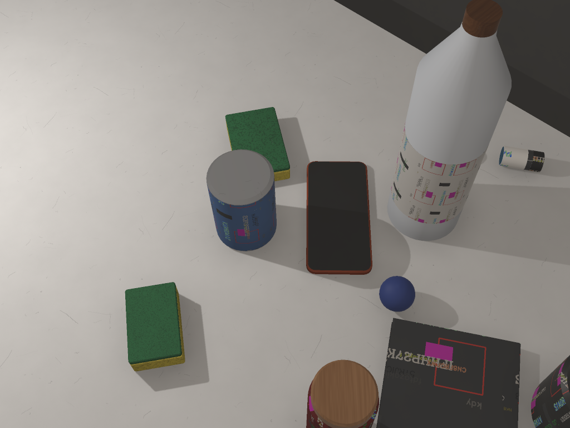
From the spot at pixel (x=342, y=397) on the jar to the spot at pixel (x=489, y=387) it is 0.22 meters.
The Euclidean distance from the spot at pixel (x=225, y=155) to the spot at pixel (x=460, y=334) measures 0.32 meters.
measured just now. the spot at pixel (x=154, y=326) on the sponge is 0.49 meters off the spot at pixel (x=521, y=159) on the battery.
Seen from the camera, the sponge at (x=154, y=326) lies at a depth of 0.69 meters.
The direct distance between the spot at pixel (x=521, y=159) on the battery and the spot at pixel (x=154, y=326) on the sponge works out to 0.49 meters.
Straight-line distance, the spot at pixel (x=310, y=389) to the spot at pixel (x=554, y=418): 0.24 meters.
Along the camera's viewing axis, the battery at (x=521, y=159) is 0.81 meters out.
